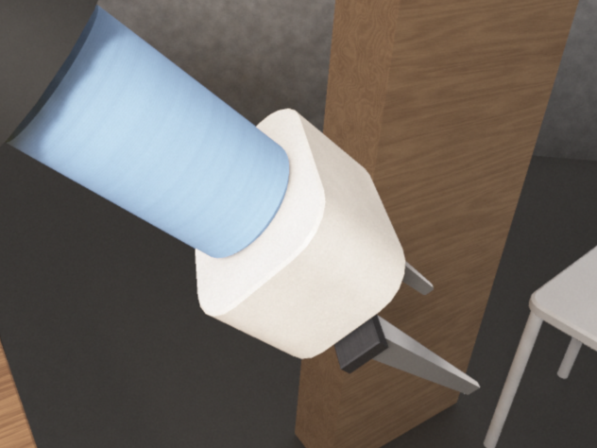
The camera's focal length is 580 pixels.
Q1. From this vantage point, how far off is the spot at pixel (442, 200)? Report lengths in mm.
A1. 1074 mm

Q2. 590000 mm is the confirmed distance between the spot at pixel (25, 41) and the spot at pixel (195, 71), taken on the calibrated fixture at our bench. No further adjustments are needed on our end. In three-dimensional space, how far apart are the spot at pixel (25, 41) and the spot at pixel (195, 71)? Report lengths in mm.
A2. That 590000 mm doesn't fit this picture. I'd estimate 2881 mm.

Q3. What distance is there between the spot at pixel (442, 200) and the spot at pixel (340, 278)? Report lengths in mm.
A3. 929 mm

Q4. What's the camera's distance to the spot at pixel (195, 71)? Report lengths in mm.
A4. 2884 mm

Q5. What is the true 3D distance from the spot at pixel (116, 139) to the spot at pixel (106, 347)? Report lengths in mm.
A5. 1621 mm

